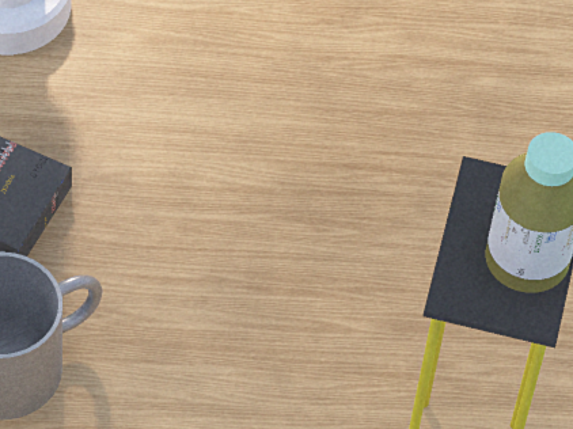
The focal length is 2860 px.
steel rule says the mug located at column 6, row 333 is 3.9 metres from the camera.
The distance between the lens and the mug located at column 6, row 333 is 3.9 metres.
